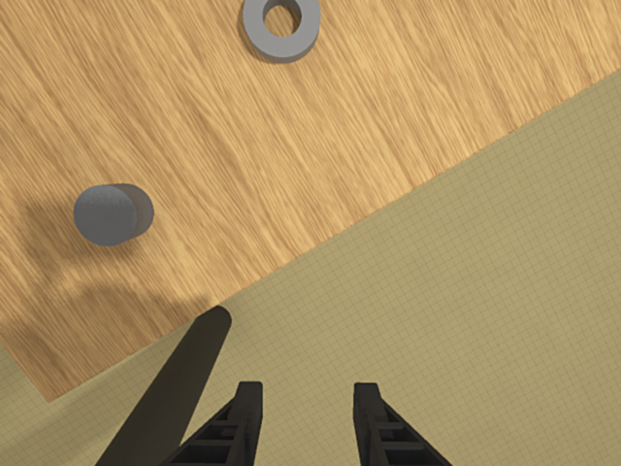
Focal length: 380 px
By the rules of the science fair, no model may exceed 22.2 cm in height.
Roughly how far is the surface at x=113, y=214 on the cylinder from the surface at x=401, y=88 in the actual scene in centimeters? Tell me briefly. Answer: roughly 27 cm
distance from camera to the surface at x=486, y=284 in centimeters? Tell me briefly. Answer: Approximately 100.7 cm.
